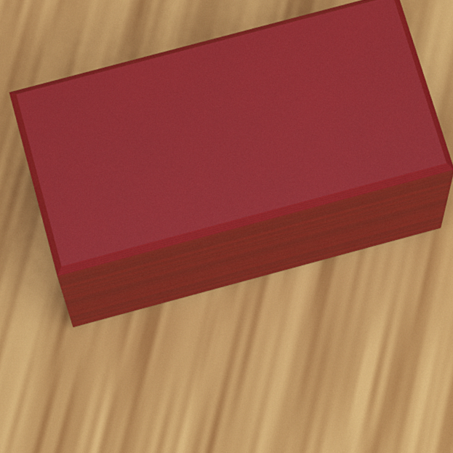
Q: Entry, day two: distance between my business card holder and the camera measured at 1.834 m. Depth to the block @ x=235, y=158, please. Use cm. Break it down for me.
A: Physical size ≈ 7.8 cm
Endpoints: (40, 210), (433, 104)
Apparent size = √((433 − 40)² + (210 − 104)²) = 407 px
Focal length ≈ 2400 px
Depth = focal length × physical size ÷ apparent size = 2400 × 7.8 ÷ 407 = 46.0 cm
